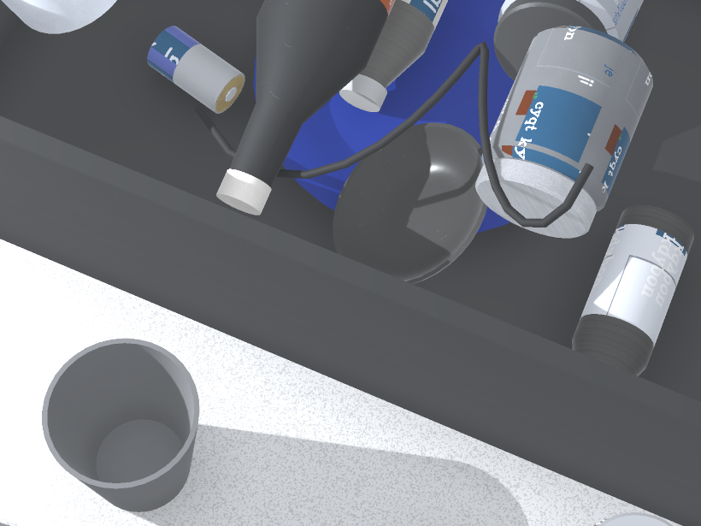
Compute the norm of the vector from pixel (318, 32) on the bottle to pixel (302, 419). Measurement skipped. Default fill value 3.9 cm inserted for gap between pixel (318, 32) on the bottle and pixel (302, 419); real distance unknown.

24.4 cm

